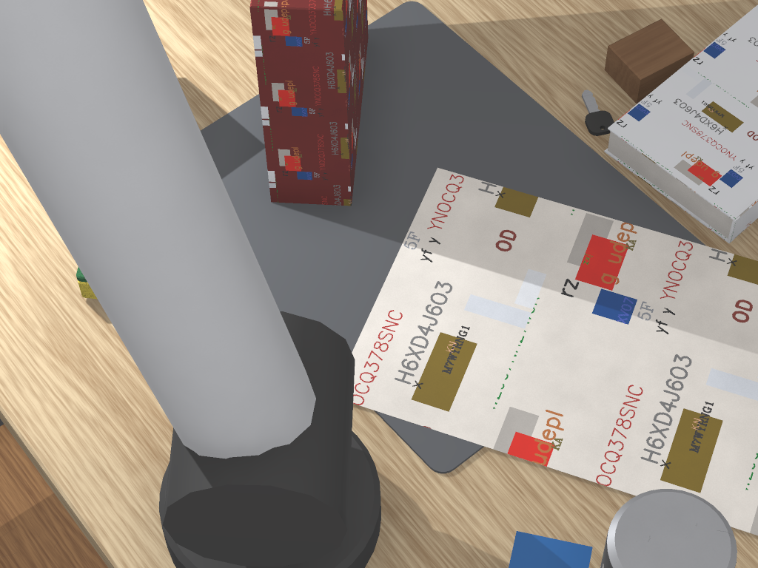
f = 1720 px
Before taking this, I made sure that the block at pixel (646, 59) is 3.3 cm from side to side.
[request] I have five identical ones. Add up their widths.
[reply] 16.5 cm.
